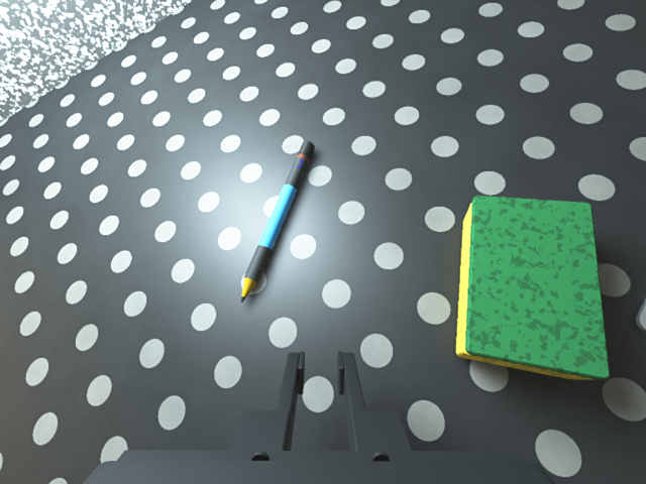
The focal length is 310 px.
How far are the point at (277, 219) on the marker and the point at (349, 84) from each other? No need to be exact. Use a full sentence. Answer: A string stretched from the point at (277, 219) on the marker to the point at (349, 84) would measure 0.15 meters.
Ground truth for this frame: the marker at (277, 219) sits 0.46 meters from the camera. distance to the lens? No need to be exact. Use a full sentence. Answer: Measured from the camera, the marker at (277, 219) is 0.46 meters away.
